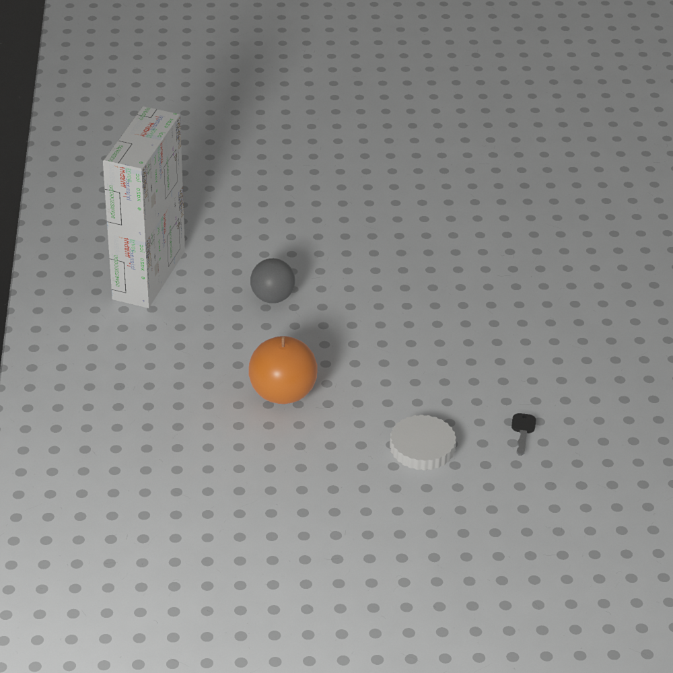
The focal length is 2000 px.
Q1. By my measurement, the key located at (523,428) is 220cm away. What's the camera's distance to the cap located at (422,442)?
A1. 217cm

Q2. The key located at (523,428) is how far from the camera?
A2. 220cm

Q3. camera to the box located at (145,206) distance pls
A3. 225cm

